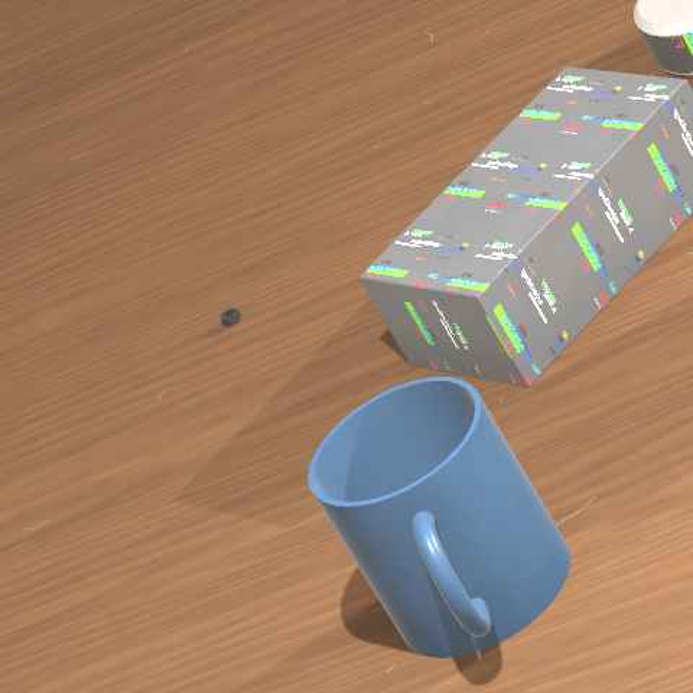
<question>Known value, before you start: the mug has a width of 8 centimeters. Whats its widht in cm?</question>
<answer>8</answer>
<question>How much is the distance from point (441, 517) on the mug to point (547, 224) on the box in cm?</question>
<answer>22</answer>
